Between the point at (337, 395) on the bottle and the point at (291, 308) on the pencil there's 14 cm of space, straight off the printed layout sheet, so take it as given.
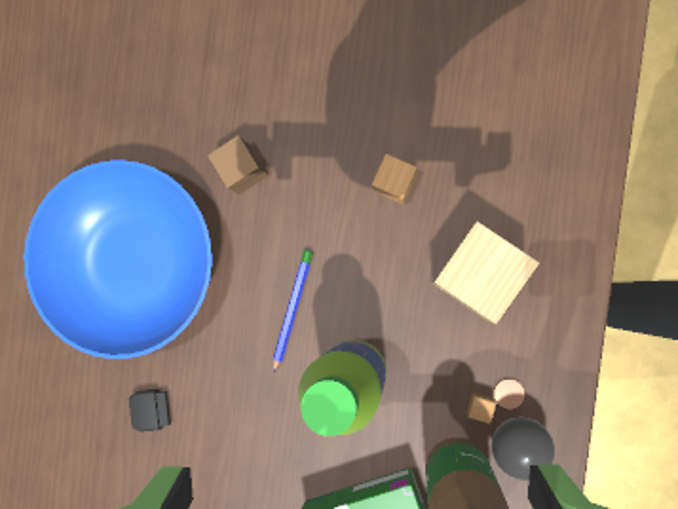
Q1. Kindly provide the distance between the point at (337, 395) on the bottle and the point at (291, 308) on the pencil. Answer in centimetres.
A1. 14

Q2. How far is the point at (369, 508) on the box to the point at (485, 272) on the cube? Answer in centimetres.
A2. 18.9

